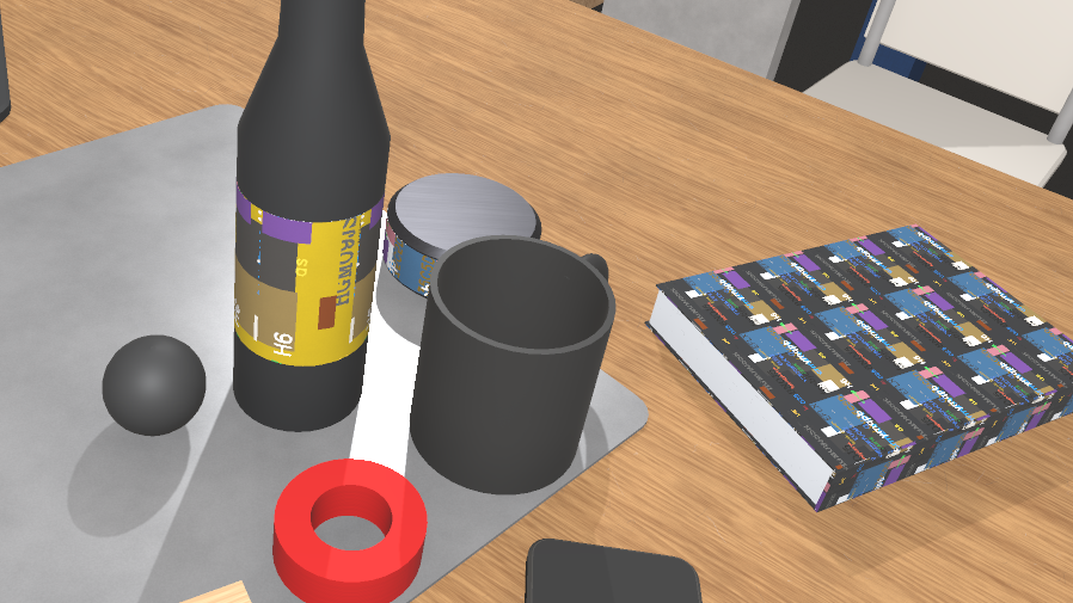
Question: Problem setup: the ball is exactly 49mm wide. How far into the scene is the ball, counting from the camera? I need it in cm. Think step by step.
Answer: Actual size: about 4.9 cm (as stated)
Endpoints: (102, 385), (206, 385)
Size in pixels = 206 - 102 = 104 px
Focal length: about 1040 px
Depth = focal length * actual size / size in pixels = 1040 * 4.9 / 104 = 49.0 cm
